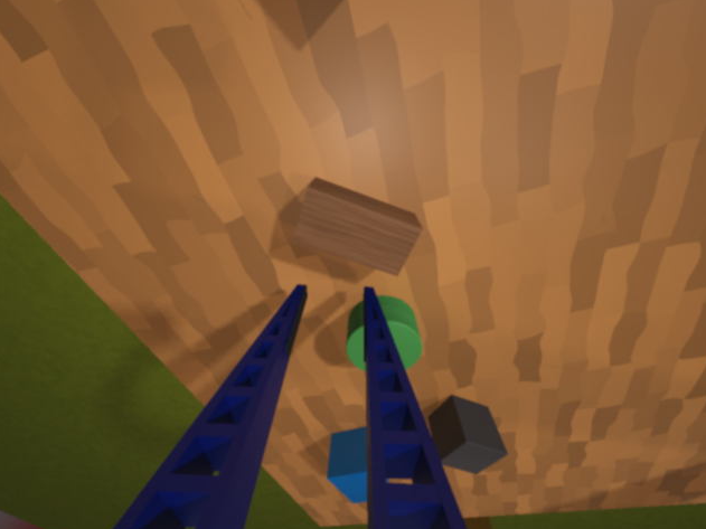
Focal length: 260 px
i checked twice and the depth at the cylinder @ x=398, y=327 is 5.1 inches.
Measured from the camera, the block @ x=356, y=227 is 4.2 inches away.
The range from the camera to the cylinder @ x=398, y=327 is 5.1 inches.
